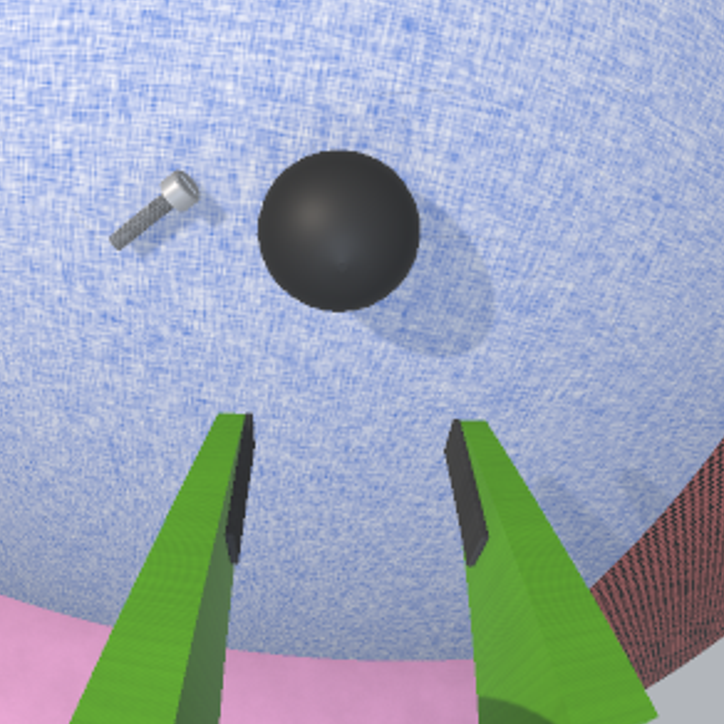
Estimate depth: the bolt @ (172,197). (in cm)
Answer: 21.8 centimeters
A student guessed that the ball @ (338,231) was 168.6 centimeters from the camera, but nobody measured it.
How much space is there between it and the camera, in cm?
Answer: 18.3 centimeters
